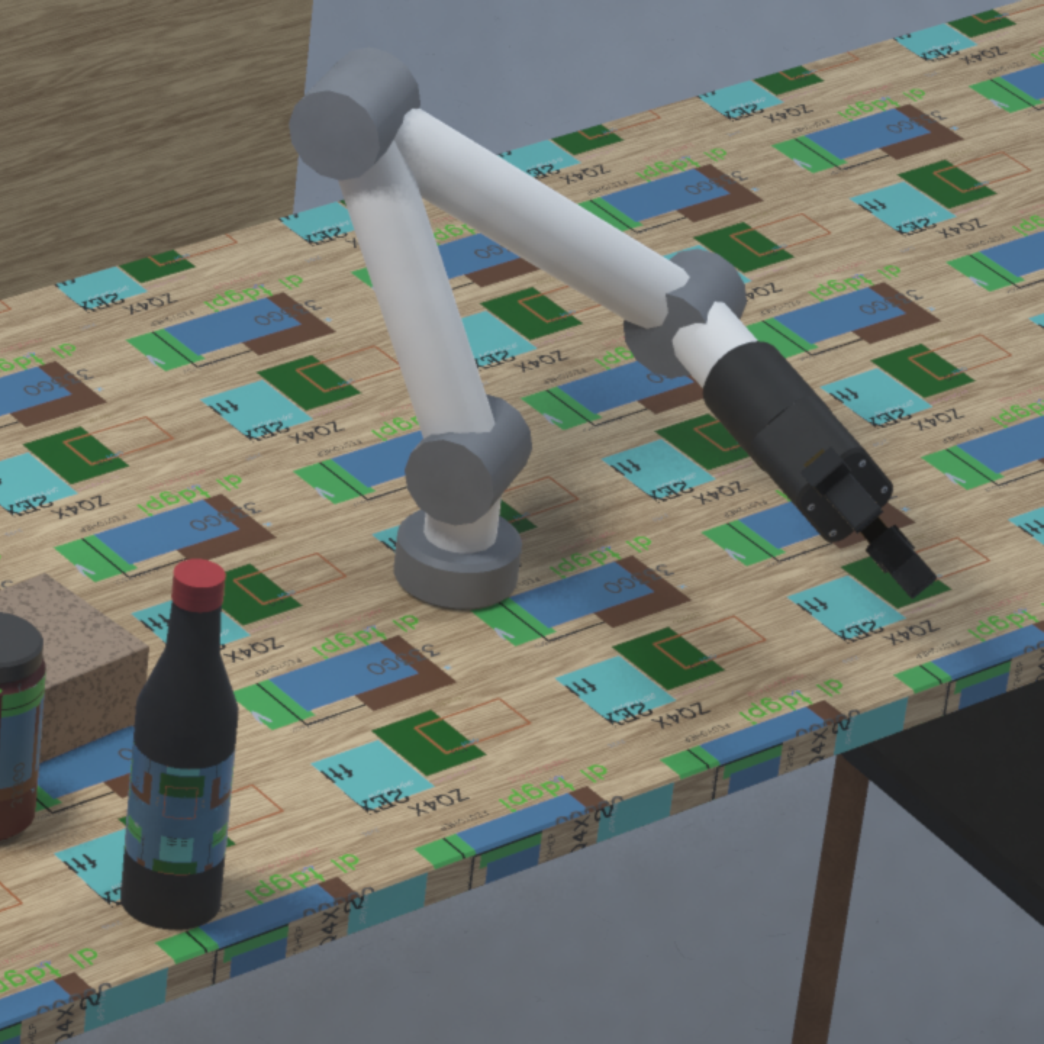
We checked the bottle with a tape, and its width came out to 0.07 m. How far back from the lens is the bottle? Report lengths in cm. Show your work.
True size ≈ 7.0 cm (from the question)
Edges: (134, 739), (235, 748)
Size in the image = sqrt((235 - 134)^2 + (748 - 739)^2) = 101 px
Focal length ≈ 6270 px
Depth = focal length * true size / size in the image = 6270 * 7.0 / 101 = 434.6 cm
